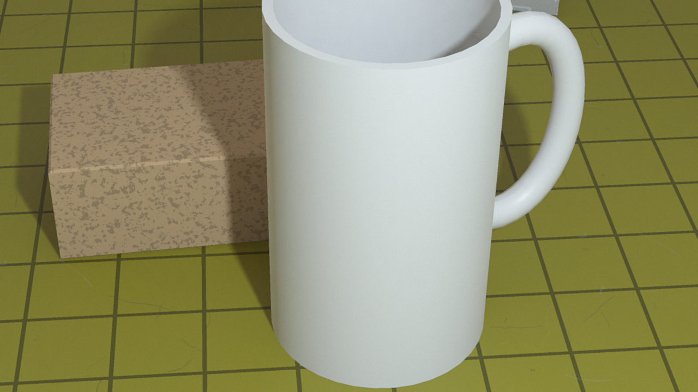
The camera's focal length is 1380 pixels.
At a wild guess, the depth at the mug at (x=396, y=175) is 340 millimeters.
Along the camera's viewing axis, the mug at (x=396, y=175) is 367 millimeters out.
